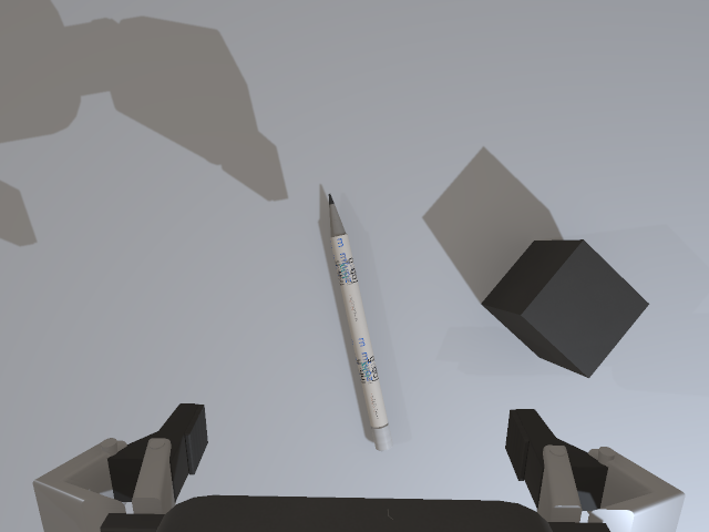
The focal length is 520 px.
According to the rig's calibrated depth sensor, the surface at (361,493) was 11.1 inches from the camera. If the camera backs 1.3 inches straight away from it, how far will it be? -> 12.4 inches.
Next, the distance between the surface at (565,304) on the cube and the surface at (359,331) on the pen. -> 4 inches.
